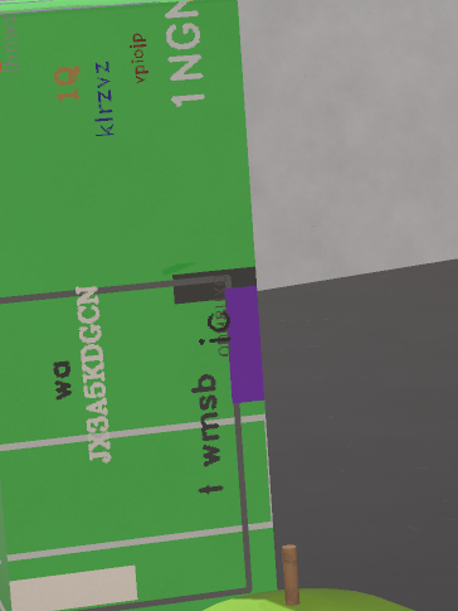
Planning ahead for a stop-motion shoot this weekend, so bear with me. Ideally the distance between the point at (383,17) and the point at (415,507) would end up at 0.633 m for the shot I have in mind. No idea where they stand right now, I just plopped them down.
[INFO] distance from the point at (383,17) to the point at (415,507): 2.356 m.
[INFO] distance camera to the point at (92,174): 0.48 m.
